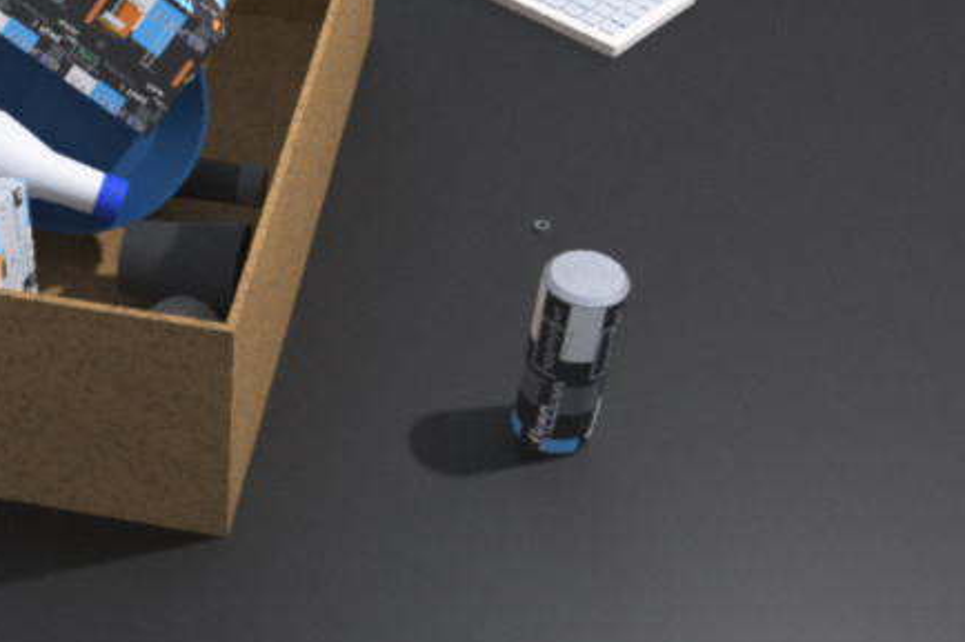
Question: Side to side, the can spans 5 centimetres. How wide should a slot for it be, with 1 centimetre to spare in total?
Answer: 6 centimetres

